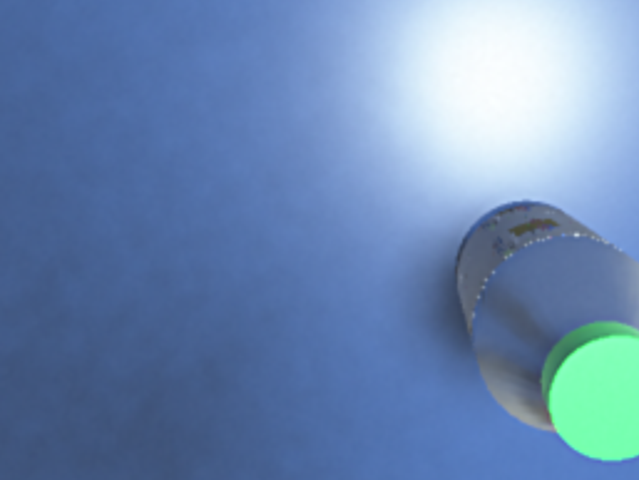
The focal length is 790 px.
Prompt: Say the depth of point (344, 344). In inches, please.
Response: around 13.2 inches

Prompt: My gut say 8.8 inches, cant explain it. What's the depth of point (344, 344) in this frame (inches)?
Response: around 13.2 inches

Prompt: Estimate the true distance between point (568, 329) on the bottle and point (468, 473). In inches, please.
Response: around 6.7 inches

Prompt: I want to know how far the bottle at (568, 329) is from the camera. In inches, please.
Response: around 7.5 inches

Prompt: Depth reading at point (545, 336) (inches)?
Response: around 7.7 inches

